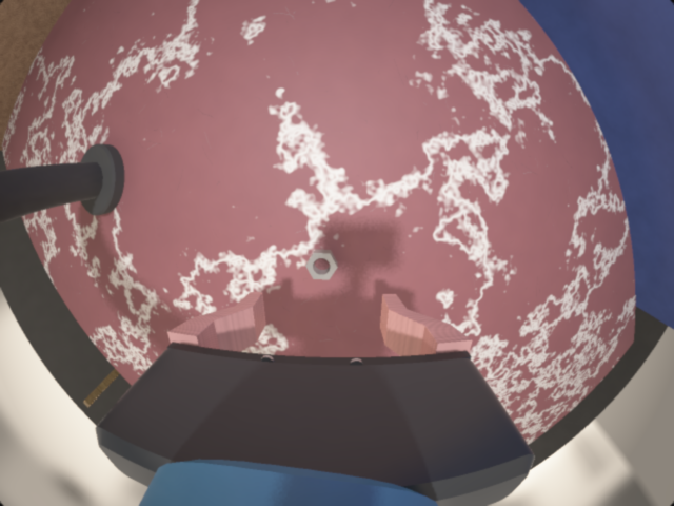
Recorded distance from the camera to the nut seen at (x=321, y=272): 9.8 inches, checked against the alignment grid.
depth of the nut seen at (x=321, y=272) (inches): 9.8
